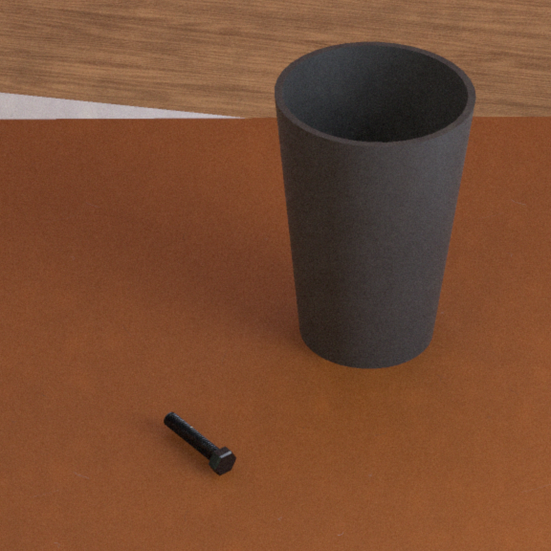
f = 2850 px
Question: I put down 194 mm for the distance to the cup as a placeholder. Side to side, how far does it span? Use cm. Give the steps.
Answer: Distance from the camera ≈ 109.3 cm
Endpoints: (284, 189), (452, 219)
Apparent span = √((452 - 284)² + (219 - 189)²) = 171 px
True span = distance from the camera × apparent span / focal length = 109.3 × 171 / 2850 = 6.6 cm
